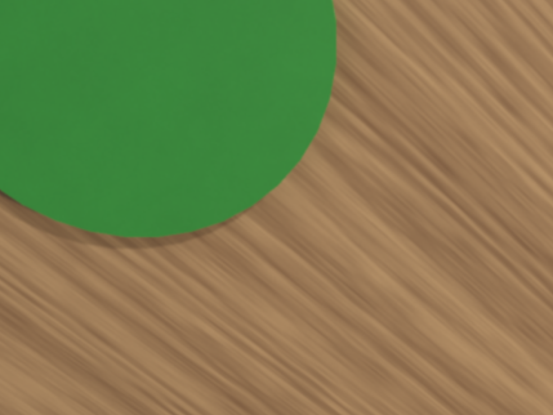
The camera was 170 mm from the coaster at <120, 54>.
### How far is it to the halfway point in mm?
85

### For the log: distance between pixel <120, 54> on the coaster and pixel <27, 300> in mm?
65

